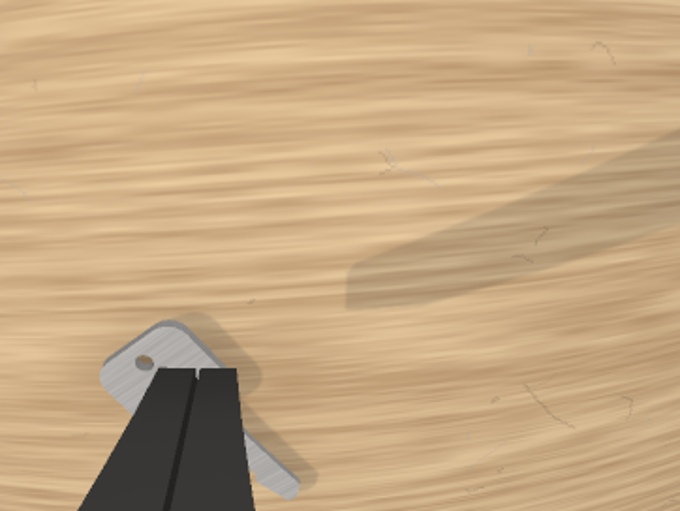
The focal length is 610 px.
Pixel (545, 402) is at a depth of 14.2 cm.
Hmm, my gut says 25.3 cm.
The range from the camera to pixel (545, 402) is 14.2 cm.
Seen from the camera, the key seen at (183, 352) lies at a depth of 11.9 cm.
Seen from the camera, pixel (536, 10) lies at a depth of 10.5 cm.
